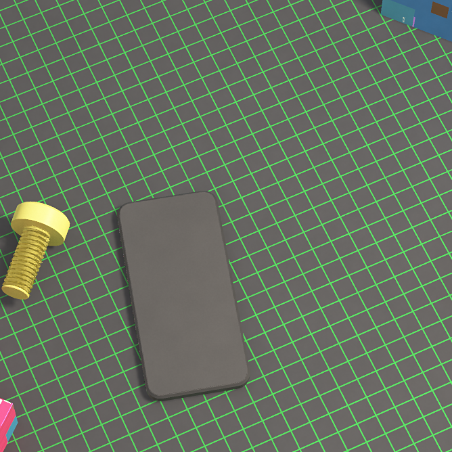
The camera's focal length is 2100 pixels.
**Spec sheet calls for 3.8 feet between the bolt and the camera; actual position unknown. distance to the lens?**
4.6 feet

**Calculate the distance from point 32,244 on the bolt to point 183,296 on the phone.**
0.3 feet

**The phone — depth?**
4.6 feet

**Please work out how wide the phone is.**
0.2 feet

